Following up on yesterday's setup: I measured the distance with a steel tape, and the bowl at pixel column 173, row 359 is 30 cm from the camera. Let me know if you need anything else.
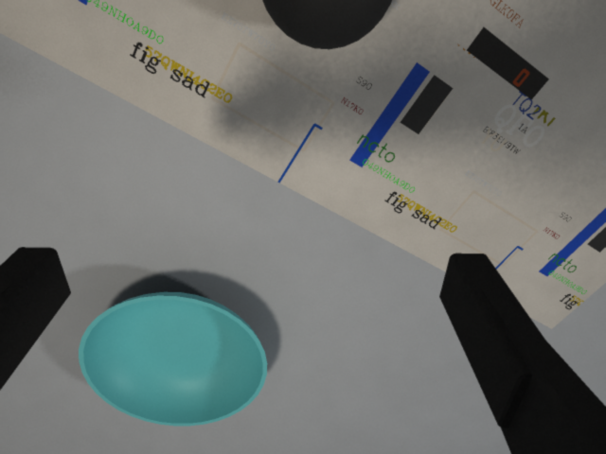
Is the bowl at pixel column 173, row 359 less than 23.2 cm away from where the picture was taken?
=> nope
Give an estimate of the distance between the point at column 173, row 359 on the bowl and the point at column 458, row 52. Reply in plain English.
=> The straight-line distance between the point at column 173, row 359 on the bowl and the point at column 458, row 52 is 27.3 cm.
